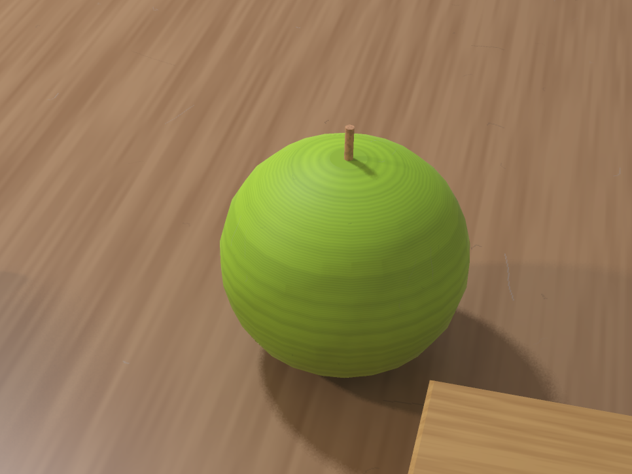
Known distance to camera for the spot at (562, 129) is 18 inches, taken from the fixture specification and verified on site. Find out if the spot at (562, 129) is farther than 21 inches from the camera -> No.
